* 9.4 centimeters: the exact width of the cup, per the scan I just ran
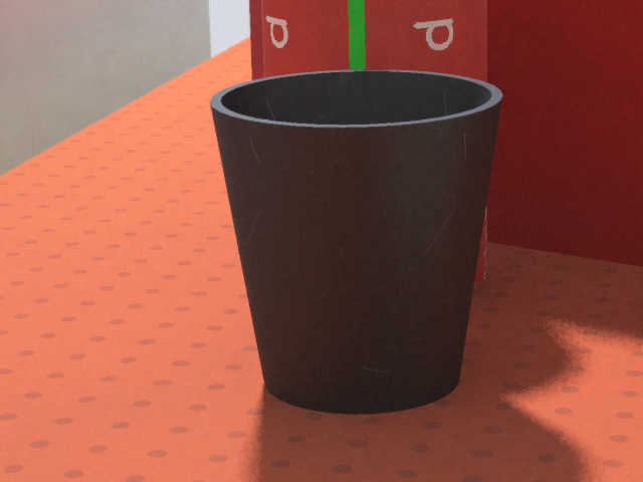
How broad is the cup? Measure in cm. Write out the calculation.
Physical span ≈ 9.4 cm (as stated)
So the width is 9.4 cm.
